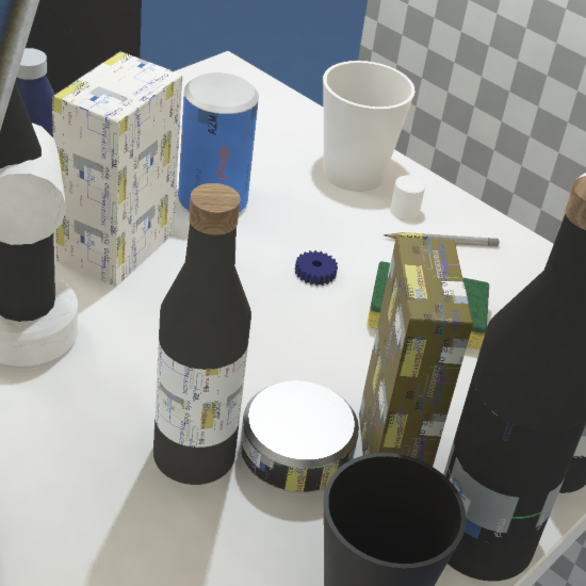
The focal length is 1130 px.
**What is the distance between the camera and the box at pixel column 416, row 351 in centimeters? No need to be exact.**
72 centimeters

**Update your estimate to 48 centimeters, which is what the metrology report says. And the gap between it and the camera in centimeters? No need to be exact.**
48 centimeters

